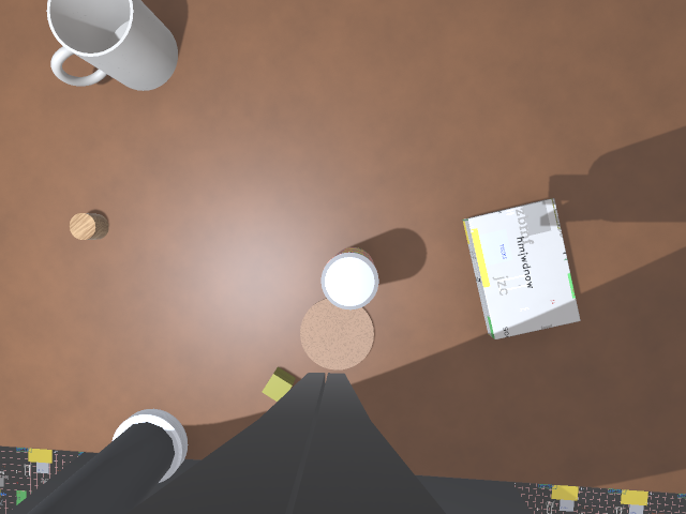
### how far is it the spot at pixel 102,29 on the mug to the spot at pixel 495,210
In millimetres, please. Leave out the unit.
508

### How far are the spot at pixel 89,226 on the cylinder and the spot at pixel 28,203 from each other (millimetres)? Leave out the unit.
103

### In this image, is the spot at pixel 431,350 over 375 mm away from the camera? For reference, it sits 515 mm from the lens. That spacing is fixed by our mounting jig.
Yes

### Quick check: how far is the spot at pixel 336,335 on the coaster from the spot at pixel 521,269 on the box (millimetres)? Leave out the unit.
231

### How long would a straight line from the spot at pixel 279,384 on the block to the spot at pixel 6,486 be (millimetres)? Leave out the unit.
1618

